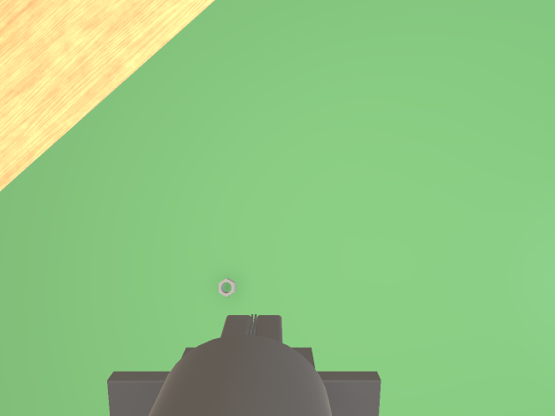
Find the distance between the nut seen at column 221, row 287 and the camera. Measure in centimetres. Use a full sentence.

Along the camera's viewing axis, the nut seen at column 221, row 287 is 22 cm out.

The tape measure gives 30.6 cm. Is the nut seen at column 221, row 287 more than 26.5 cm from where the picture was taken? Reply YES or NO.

YES

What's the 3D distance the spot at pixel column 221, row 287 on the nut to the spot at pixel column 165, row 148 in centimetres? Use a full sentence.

A string stretched from the spot at pixel column 221, row 287 on the nut to the spot at pixel column 165, row 148 would measure 13.8 cm.

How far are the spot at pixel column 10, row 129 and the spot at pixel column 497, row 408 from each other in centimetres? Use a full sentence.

The segment joining the spot at pixel column 10, row 129 and the spot at pixel column 497, row 408 has a length of 223.2 cm.

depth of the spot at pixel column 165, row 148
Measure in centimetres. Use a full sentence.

Relative to the camera, the spot at pixel column 165, row 148 sits at a depth of 33.2 cm.

